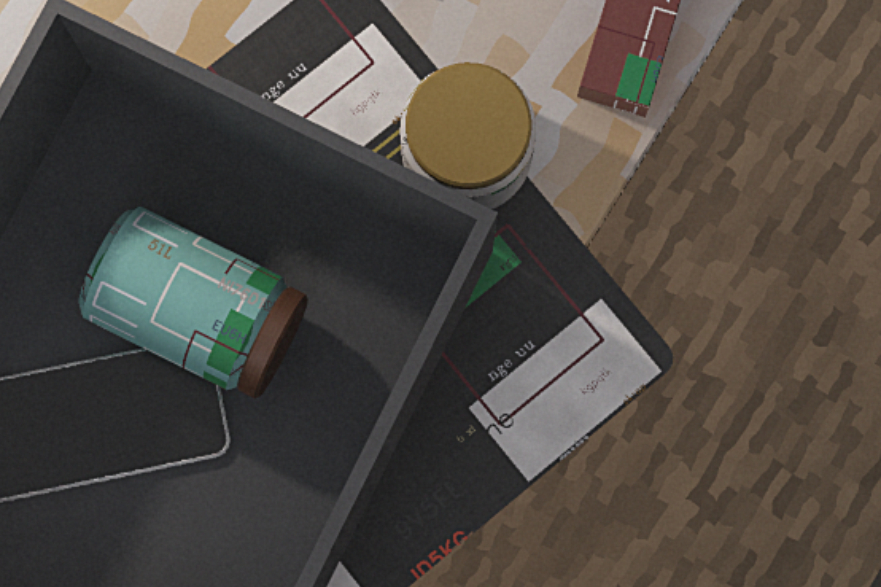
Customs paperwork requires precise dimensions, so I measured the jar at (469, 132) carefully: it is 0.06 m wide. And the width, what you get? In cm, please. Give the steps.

Physical span ≈ 6.0 cm (given)
So the width is 6.0 cm.
